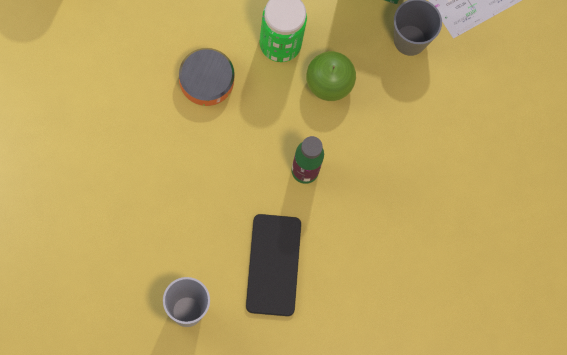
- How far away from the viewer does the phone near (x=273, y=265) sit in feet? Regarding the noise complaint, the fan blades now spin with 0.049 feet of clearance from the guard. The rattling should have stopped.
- 6.6 feet
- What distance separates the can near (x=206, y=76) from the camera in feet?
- 6.8 feet
